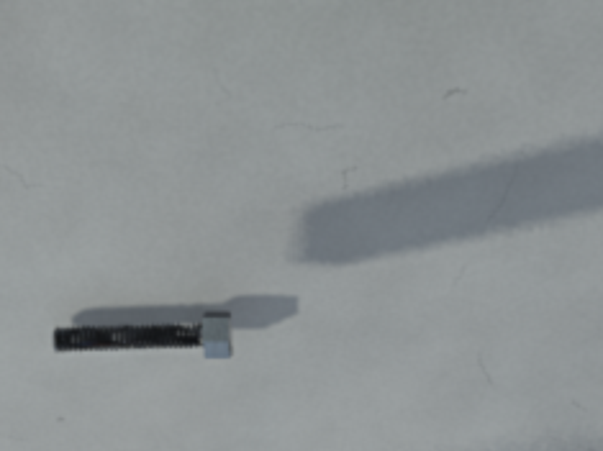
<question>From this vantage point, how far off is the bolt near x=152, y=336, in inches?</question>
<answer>5.8 inches</answer>
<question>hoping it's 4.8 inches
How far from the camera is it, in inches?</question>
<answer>5.8 inches</answer>
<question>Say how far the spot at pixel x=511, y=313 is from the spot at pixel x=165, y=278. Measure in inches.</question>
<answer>2.5 inches</answer>
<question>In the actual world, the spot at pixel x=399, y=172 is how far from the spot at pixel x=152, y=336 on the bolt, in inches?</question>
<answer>2.1 inches</answer>
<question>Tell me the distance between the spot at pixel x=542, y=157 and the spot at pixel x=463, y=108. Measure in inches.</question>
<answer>0.6 inches</answer>
